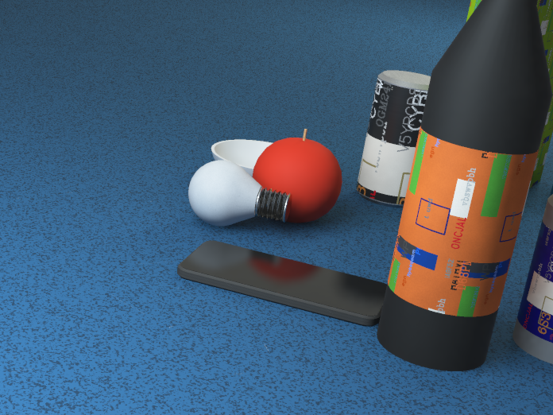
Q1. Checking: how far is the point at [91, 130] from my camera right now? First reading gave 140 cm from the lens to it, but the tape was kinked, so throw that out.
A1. 110.8 cm

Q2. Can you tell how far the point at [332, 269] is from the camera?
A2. 83.3 cm

